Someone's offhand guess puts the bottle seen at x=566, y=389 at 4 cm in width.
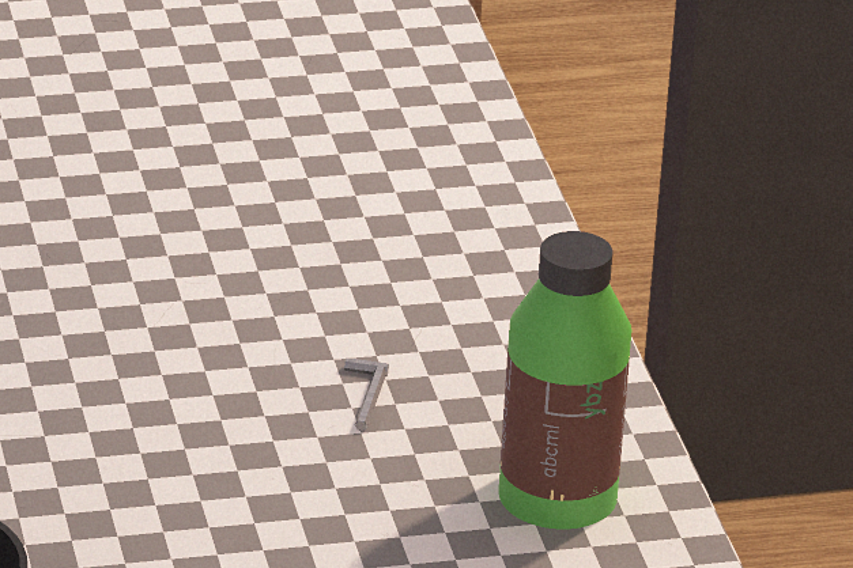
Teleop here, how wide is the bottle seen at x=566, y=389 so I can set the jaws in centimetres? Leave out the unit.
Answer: 5
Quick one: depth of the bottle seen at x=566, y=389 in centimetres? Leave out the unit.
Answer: 172
